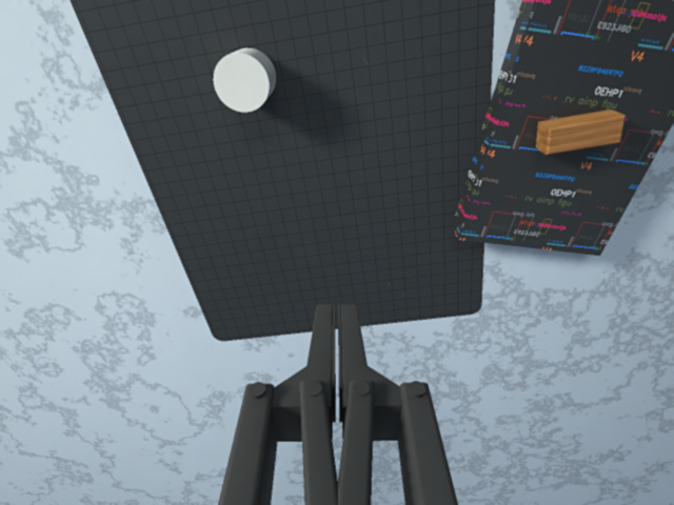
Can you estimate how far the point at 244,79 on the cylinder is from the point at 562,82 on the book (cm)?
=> 20.5
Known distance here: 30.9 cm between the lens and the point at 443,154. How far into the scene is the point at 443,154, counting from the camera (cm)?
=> 30.9
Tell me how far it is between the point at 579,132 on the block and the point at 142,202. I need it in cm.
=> 32.8
